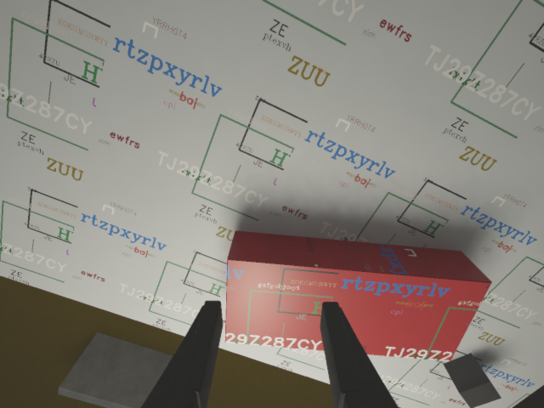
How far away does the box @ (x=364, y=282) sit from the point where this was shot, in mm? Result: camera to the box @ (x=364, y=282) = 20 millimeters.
It looks closer to 275 millimeters, so I'd double-check that 20 millimeters.
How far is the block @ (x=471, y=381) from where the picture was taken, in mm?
364 millimeters
